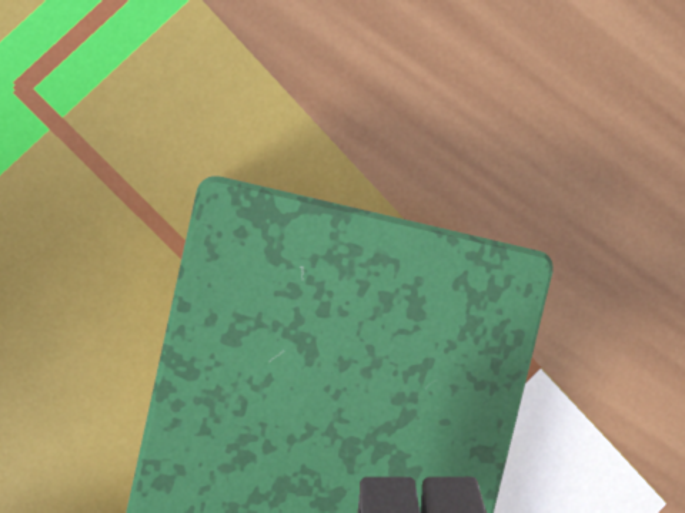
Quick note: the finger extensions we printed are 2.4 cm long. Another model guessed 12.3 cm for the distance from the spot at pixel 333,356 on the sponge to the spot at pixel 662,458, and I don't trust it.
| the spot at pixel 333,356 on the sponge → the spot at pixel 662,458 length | 9.2 cm |
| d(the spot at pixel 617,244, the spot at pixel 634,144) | 2.2 cm |
